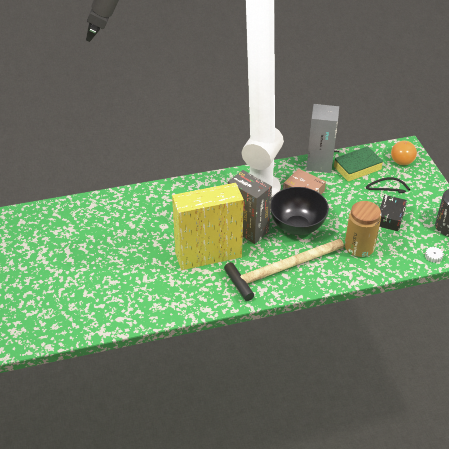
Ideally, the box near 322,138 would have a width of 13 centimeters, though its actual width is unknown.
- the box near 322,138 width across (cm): 7
